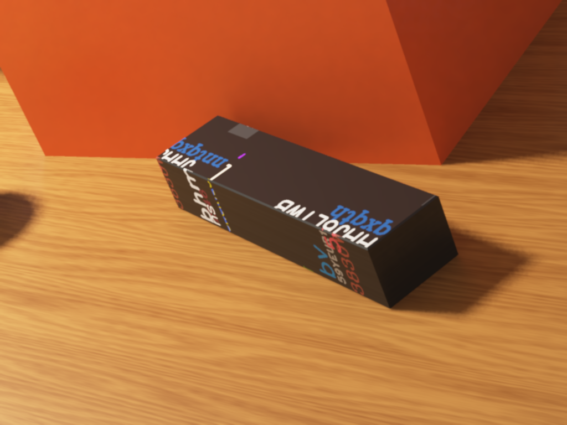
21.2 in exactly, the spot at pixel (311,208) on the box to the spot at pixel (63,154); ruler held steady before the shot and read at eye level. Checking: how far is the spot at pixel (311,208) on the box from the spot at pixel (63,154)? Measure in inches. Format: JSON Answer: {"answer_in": 21.2}
